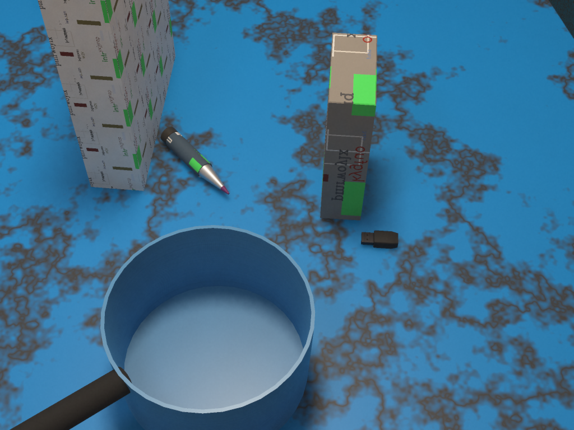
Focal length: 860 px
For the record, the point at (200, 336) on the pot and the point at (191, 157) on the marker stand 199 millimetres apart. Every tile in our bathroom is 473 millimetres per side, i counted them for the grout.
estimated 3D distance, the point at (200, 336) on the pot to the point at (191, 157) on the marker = 199 millimetres.
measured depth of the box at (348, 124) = 737 millimetres.
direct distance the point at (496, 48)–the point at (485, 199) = 225 millimetres.
